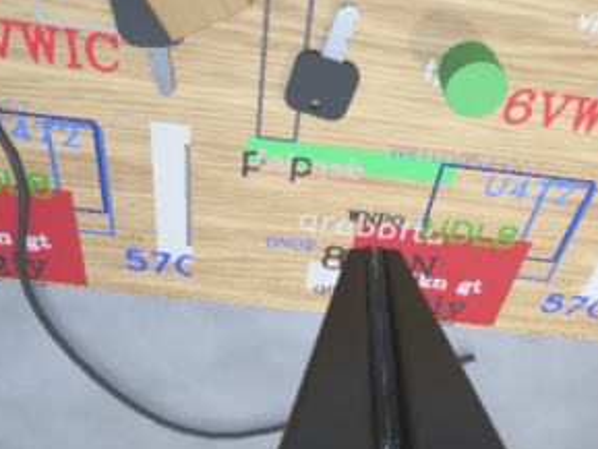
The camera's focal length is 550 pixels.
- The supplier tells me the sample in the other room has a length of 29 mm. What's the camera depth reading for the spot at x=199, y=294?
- About 300 mm
